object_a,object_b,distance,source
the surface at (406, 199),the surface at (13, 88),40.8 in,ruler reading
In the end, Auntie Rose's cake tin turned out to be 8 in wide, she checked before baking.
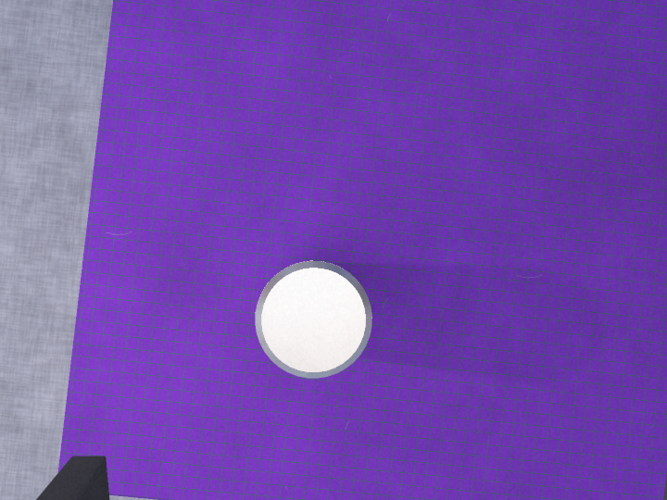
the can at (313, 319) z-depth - 16.2 in
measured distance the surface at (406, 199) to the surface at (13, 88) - 40.8 in
